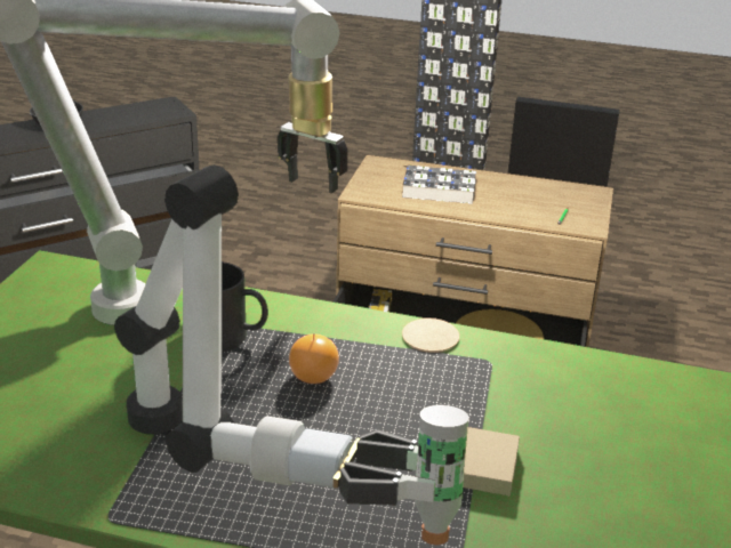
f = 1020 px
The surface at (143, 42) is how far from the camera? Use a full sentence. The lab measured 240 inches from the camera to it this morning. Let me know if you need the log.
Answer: In camera coordinates, the surface at (143, 42) has a depth of 240 inches.
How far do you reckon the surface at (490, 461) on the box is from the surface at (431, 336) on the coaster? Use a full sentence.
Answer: In the real scene, the surface at (490, 461) on the box and the surface at (431, 336) on the coaster are separated by 14.3 inches, point to point.
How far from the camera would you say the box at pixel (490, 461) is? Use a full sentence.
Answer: The distance from the camera to the box at pixel (490, 461) is 58.4 inches.
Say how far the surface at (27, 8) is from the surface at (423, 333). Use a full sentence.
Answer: A straight line from the surface at (27, 8) to the surface at (423, 333) would be 32.8 inches long.
